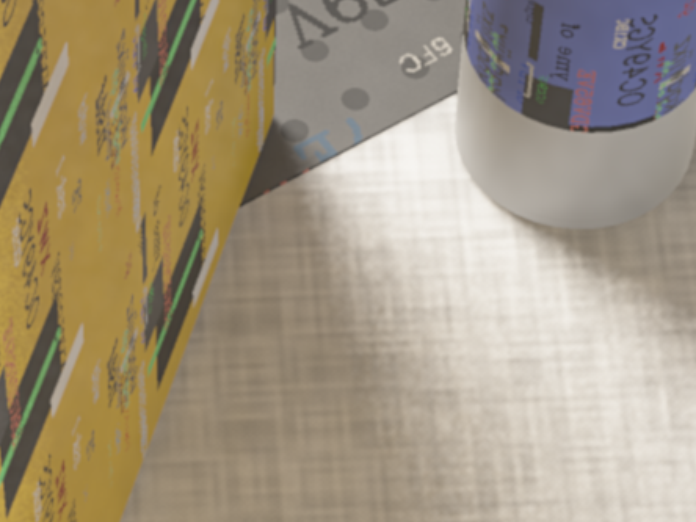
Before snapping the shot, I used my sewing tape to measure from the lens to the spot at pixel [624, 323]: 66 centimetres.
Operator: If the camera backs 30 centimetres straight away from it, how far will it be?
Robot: 96 centimetres
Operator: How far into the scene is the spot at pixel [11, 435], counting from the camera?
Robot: 52.6 centimetres
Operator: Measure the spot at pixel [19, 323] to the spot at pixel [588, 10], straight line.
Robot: 14.7 centimetres
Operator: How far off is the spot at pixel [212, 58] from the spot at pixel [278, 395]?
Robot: 7.3 centimetres
